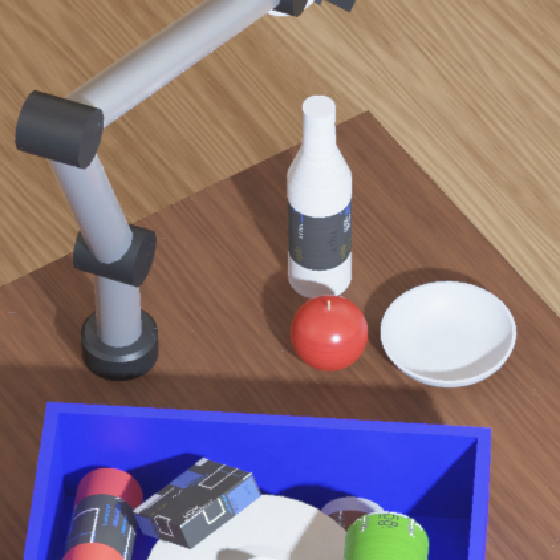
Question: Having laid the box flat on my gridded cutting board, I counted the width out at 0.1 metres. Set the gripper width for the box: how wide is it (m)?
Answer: 0.1

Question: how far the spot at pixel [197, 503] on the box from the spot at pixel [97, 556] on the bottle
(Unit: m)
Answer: 0.1

